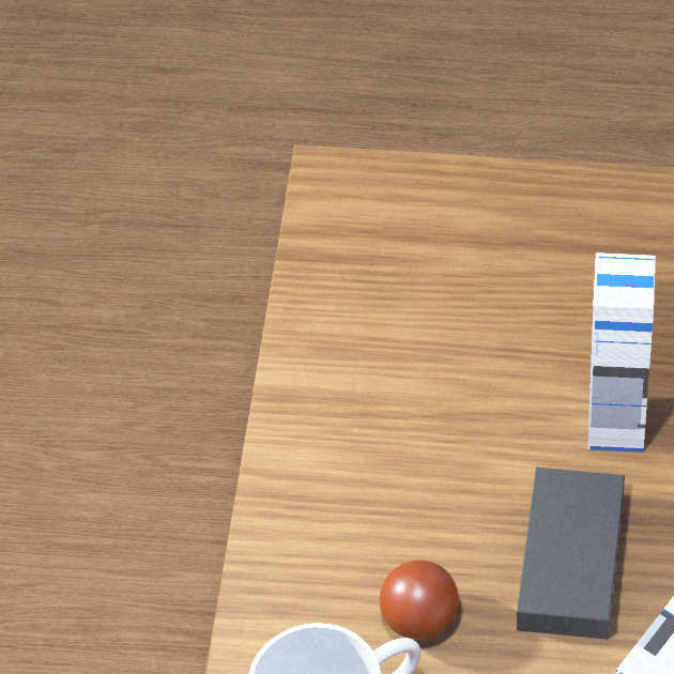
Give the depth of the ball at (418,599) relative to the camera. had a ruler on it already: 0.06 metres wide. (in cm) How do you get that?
Real size ≈ 6.0 cm (your figure)
Edge pixels: (379, 599), (458, 599)
Size in pixels = 458 − 379 = 79 px
Focal length ≈ 2430 px
Depth = focal length × real size / size in pixels = 2430 × 6.0 / 79 = 184.6 cm
